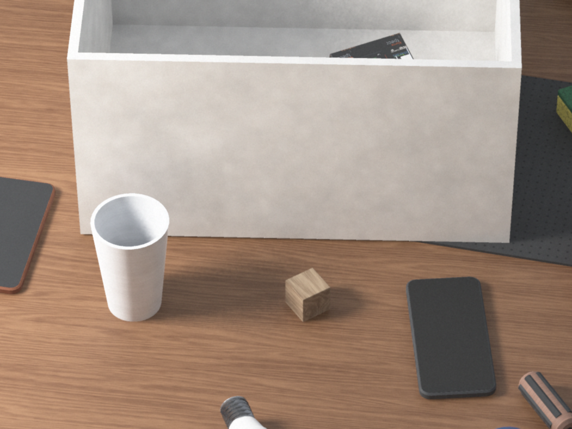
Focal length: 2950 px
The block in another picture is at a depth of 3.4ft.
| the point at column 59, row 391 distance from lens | 8.6ft |
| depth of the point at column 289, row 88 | 8.6ft |
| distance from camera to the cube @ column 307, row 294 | 8.7ft |
